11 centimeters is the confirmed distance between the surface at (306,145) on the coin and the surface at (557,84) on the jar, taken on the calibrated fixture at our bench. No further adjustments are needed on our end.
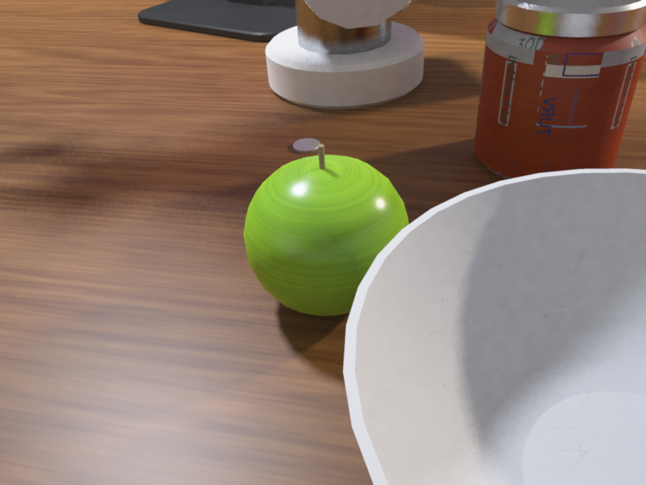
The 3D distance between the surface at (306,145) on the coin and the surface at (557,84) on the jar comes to 11 centimeters.
